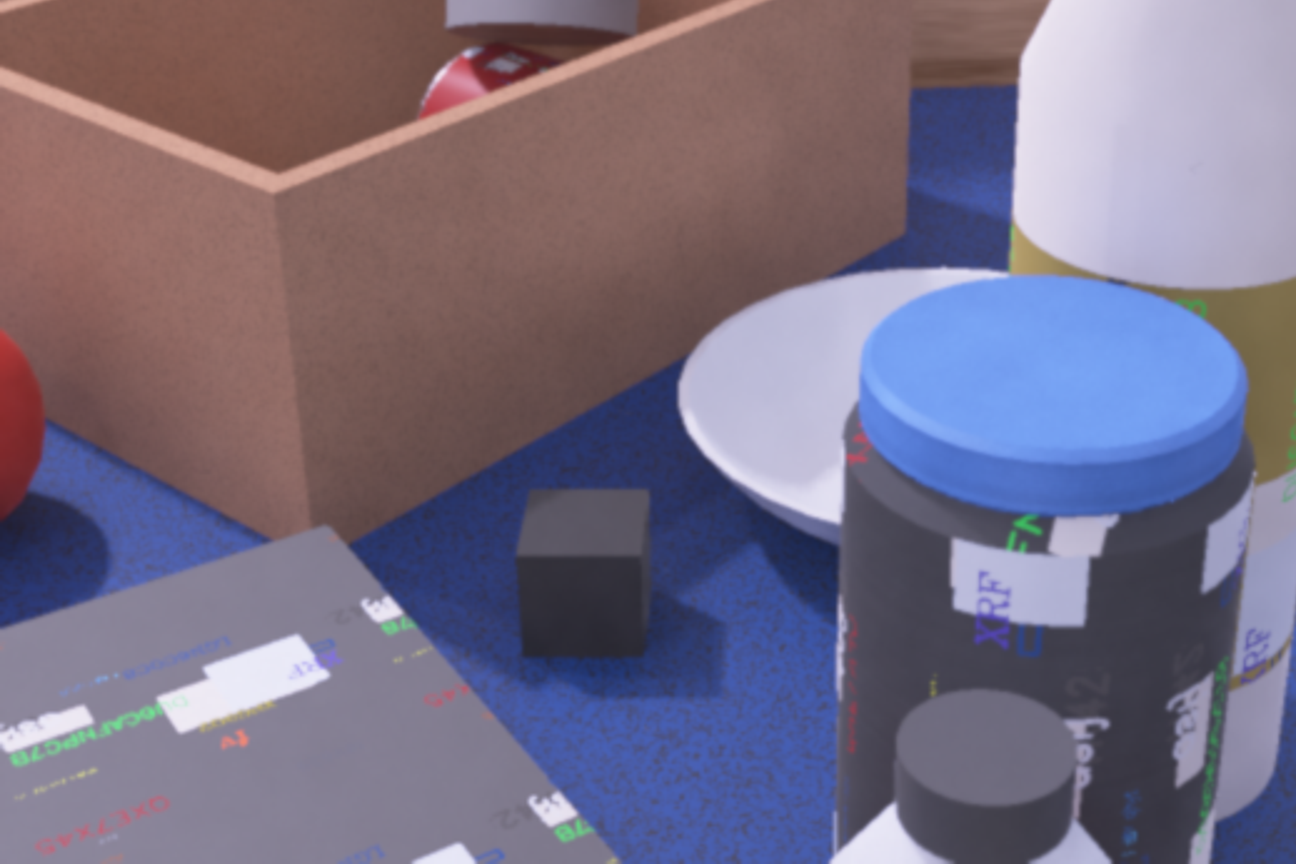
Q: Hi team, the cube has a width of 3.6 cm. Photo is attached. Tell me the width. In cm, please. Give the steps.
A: Real size = 3.6 cm (from the question)
There's nothing to calculate: the width is 3.6 cm.
